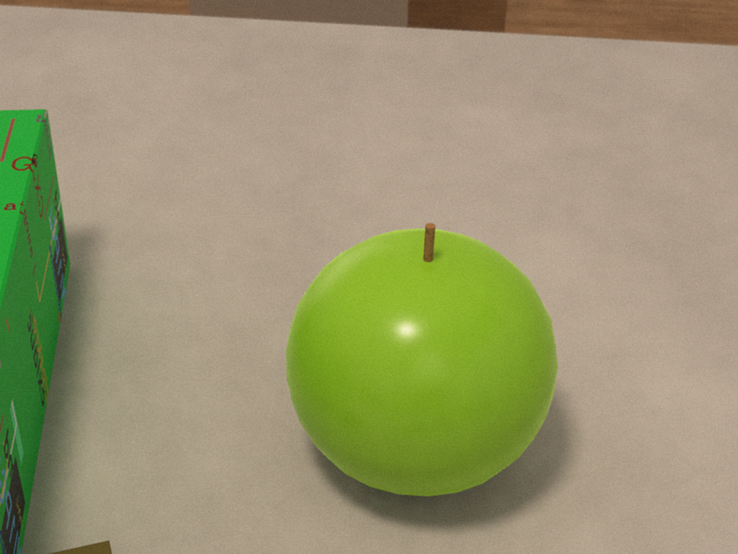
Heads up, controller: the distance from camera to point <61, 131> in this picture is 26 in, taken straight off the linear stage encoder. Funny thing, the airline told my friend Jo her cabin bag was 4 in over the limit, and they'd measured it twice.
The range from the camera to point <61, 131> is 26 in.
